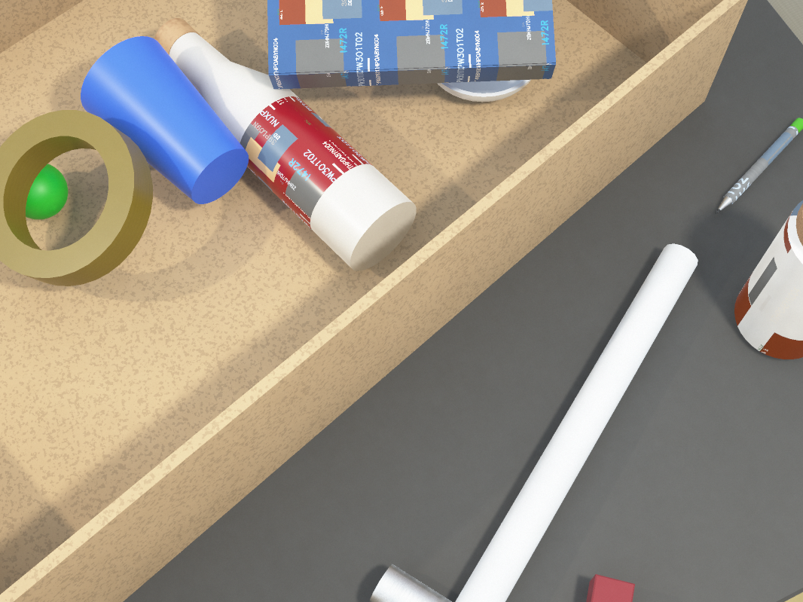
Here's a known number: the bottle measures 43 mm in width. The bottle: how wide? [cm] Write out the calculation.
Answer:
Actual span ~ 4.3 cm (your figure)
There's nothing to calculate: the width is 4.3 cm.
